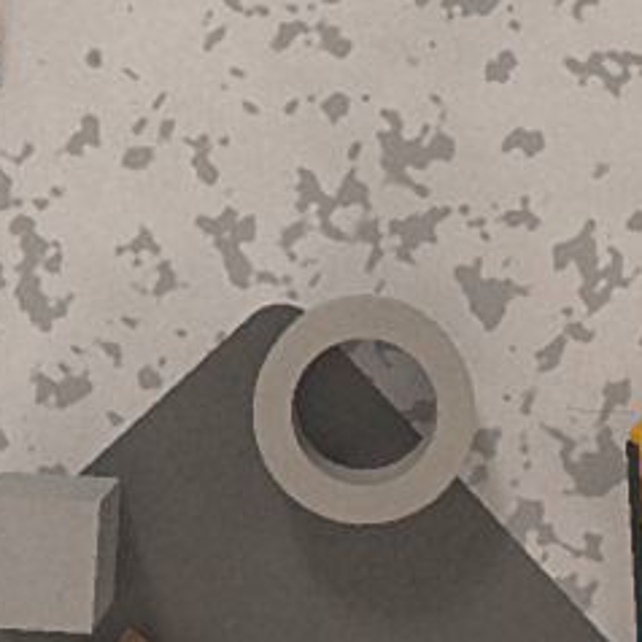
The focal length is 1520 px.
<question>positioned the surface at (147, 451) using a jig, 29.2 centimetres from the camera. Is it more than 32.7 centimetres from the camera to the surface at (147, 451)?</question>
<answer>no</answer>
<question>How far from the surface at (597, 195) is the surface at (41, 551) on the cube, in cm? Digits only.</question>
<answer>12</answer>
